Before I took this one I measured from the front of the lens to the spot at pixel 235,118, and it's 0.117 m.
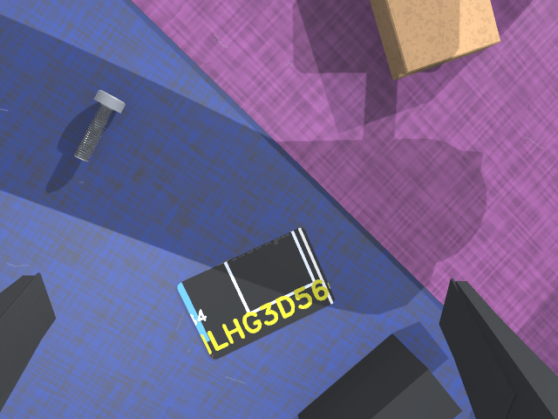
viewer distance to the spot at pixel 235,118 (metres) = 0.117
